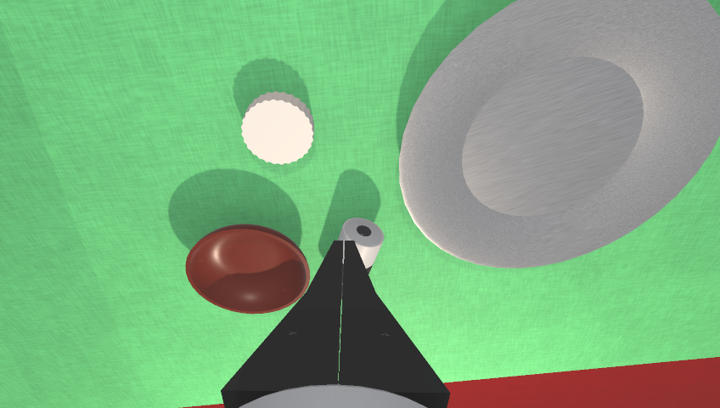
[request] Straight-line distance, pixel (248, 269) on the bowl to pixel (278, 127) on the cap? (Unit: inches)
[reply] 5.5
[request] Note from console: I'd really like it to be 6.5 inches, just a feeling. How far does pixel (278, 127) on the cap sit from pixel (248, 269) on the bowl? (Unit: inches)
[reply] 5.5
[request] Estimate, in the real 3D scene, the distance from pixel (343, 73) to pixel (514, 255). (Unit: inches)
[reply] 8
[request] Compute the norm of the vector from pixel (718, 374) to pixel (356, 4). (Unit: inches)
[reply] 107.2
